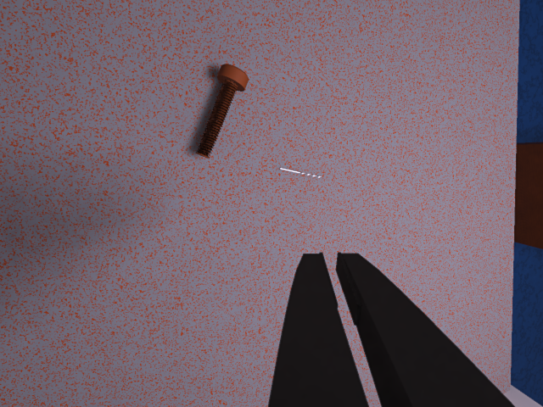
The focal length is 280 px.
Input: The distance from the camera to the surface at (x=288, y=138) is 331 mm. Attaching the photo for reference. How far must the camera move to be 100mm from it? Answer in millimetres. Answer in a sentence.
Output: That would be 231mm.
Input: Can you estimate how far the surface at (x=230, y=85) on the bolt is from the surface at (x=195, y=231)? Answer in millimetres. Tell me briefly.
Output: Straight line: 160mm.
